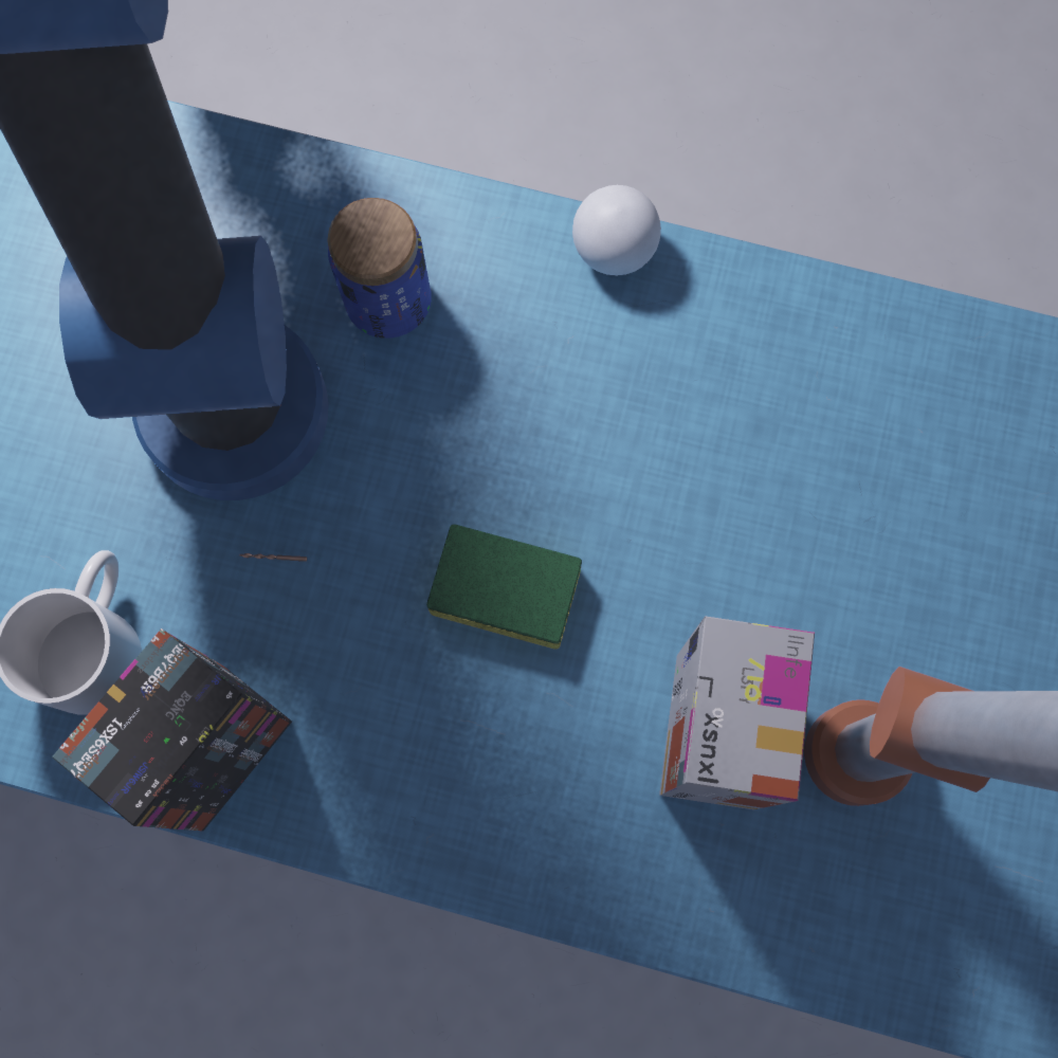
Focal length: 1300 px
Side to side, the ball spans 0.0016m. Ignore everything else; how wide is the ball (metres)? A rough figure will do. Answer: I think there's been a mix-up: it looks like 0.06m, not 0.0016m.
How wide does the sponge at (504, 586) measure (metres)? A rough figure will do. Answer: about 0.07m
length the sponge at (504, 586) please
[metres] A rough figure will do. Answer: about 0.1m
